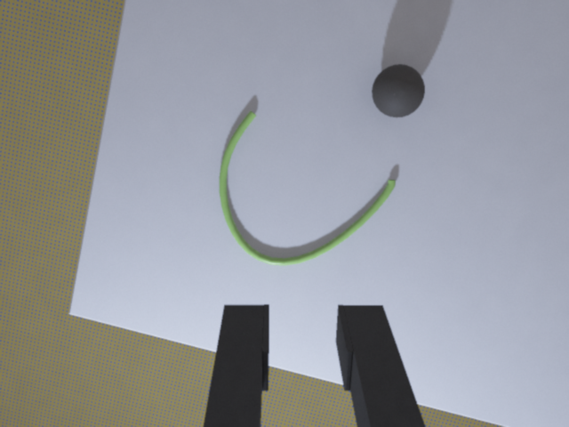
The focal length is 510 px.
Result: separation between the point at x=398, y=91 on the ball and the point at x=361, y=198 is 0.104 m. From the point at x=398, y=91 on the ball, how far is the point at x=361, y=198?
I get 0.104 m.
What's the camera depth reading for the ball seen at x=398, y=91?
It's 0.399 m away.
